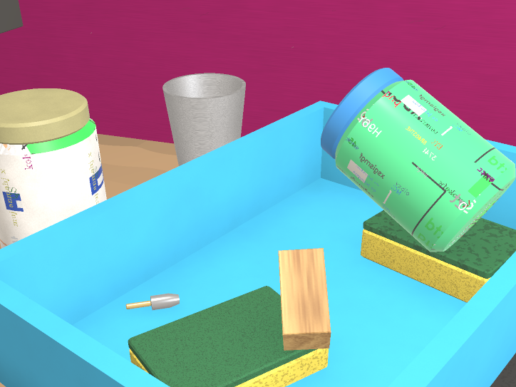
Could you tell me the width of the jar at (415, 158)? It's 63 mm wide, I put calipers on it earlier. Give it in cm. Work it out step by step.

Real size = 6.3 cm (as stated)
No estimate is needed, so the answer is 6.3 cm.
